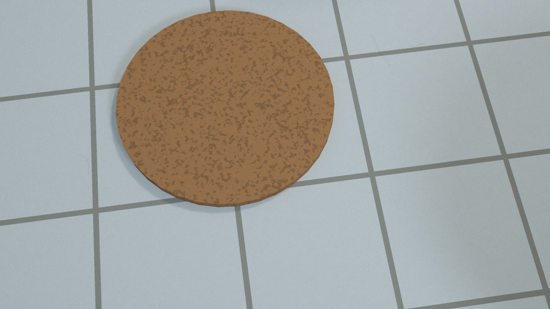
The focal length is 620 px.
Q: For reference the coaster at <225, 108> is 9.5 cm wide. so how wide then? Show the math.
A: Real span ≈ 9.5 cm (as stated)
There's nothing to calculate: the width is 9.5 cm.
